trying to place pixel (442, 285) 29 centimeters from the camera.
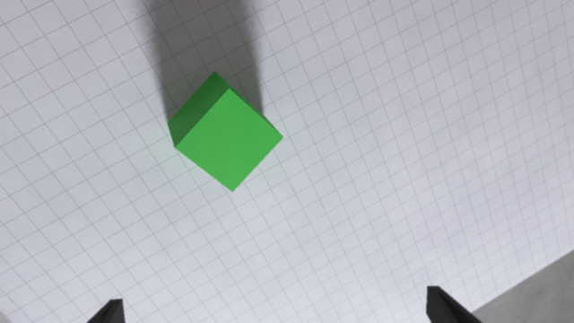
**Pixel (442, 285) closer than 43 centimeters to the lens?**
yes

